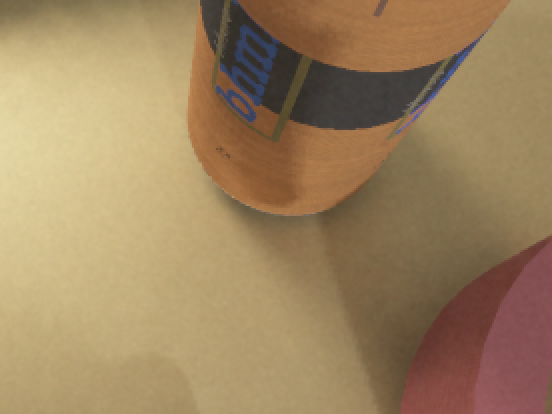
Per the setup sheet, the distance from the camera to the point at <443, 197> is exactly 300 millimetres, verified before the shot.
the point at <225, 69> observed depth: 211 millimetres
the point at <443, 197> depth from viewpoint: 300 millimetres
